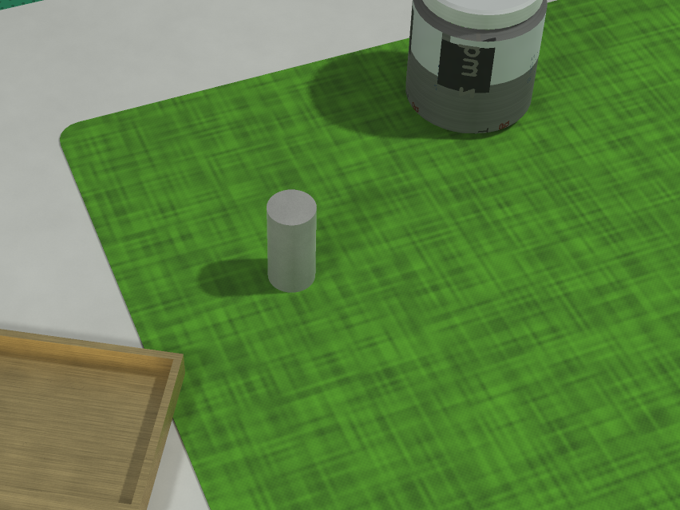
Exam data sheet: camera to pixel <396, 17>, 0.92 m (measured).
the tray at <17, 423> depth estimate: 0.688 m
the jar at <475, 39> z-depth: 0.784 m
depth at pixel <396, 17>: 0.92 m
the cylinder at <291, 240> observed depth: 0.724 m
